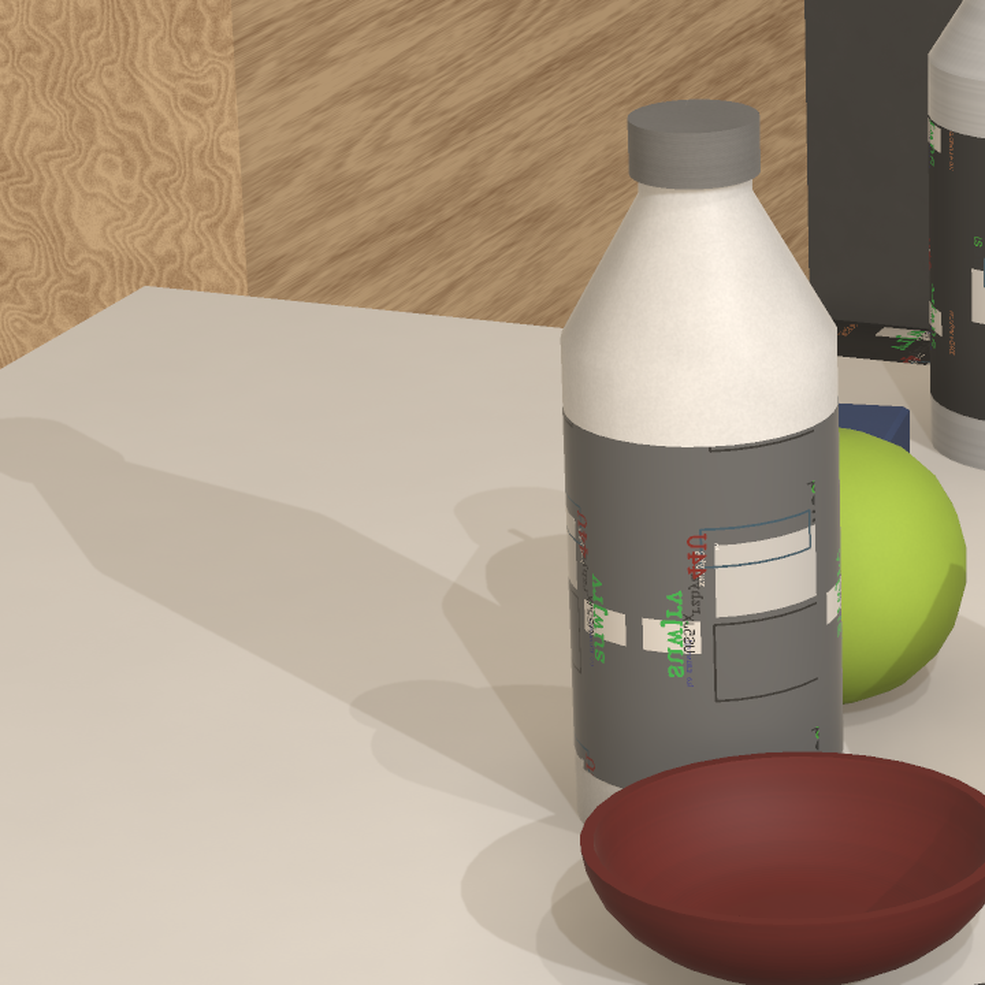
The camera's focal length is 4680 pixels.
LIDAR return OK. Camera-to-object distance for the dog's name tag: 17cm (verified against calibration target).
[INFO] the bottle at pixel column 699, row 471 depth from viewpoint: 105.2cm
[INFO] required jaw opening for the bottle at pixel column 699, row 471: 6.3cm
